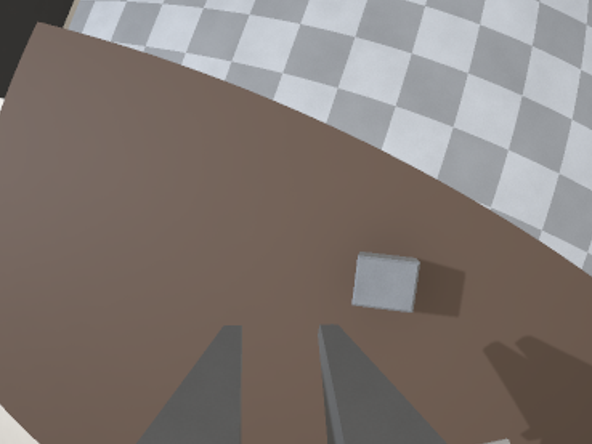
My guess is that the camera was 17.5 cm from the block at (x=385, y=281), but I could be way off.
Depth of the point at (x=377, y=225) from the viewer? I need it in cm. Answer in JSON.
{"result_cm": 21.6}
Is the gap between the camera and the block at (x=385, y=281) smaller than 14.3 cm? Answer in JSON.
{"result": false}
